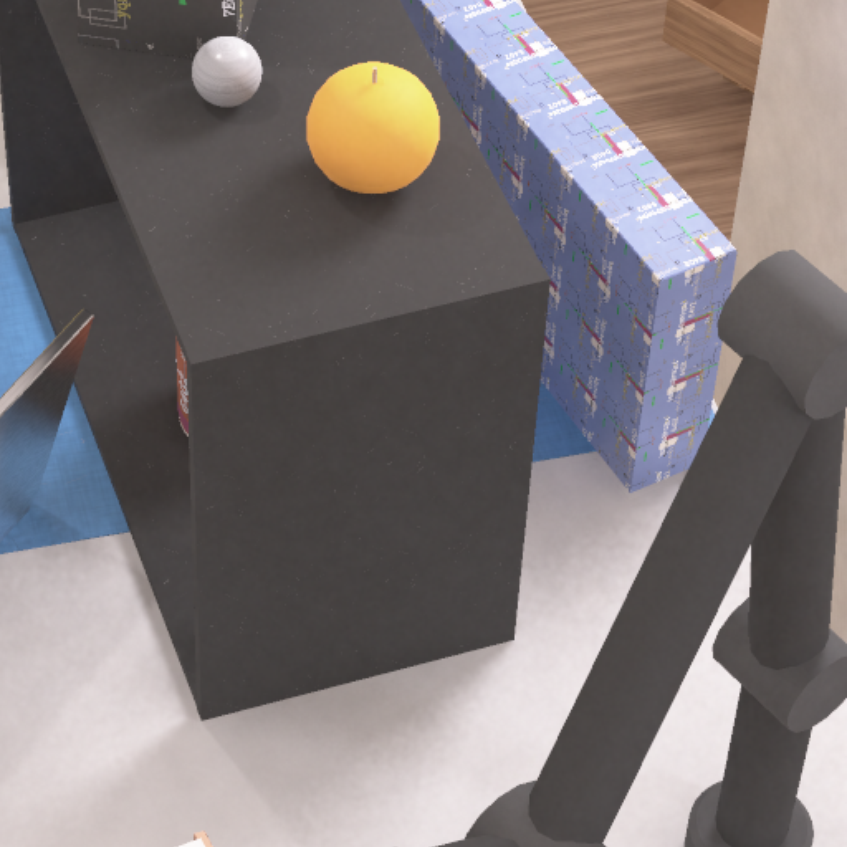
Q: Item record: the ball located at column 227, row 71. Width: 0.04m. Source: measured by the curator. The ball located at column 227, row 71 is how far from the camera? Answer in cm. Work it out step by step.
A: Real span = 4.0 cm (from the question)
Endpoints: (192, 71), (260, 71)
Span in the image = 260 − 192 = 68 px
Focal length ≈ 3060 px
Distance = focal length × real span / span in the image = 3060 × 4.0 / 68 = 180.0 cm
